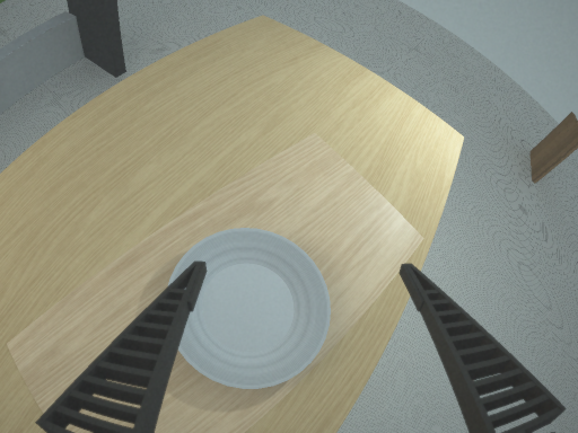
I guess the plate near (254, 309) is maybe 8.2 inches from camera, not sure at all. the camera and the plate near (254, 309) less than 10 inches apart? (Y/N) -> N
